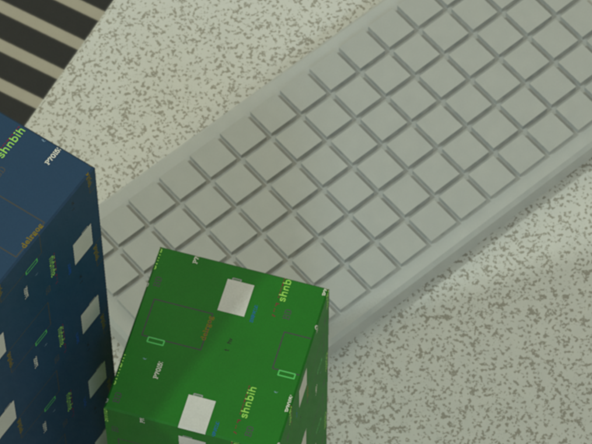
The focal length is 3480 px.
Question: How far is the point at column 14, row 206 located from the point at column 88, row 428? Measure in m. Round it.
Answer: 0.2 metres

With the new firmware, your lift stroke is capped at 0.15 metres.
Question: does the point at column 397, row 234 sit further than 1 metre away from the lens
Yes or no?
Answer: yes

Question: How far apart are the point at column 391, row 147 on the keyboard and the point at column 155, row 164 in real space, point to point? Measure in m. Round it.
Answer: 0.1 metres

